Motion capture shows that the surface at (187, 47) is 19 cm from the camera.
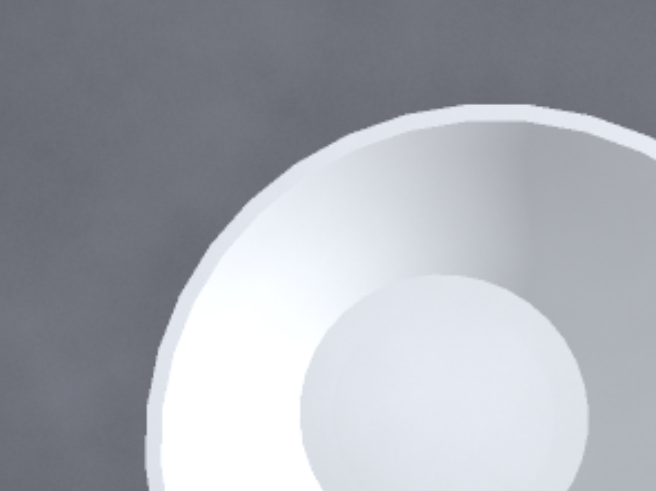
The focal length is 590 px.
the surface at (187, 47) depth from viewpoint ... 19 cm.
